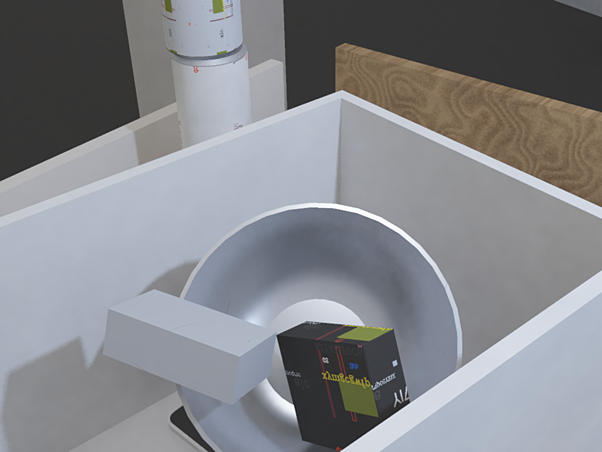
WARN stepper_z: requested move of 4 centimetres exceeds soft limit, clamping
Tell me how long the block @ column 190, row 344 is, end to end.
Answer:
approximately 10.4 centimetres
